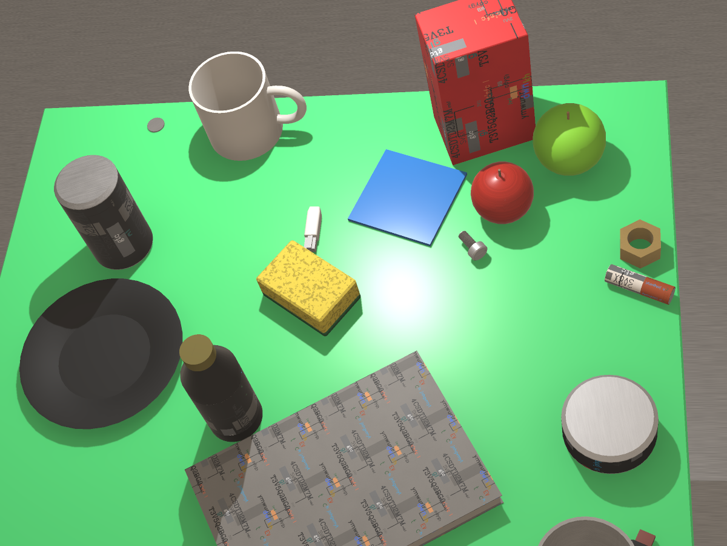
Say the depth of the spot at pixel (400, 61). roughly 2.56 m
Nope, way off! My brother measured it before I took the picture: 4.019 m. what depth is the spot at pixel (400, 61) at 4.019 m
